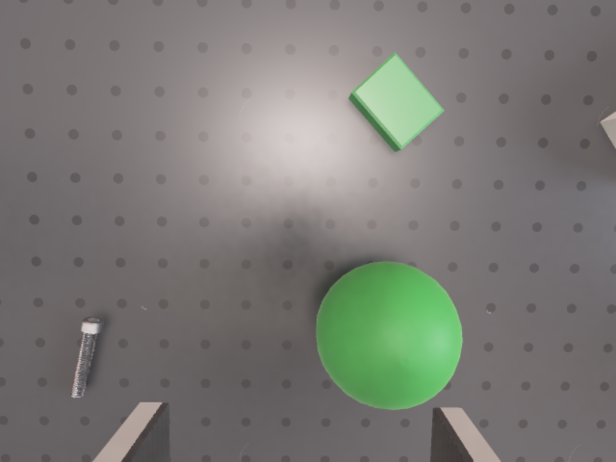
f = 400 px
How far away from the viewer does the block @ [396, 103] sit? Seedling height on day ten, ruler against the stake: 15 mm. ~174 mm
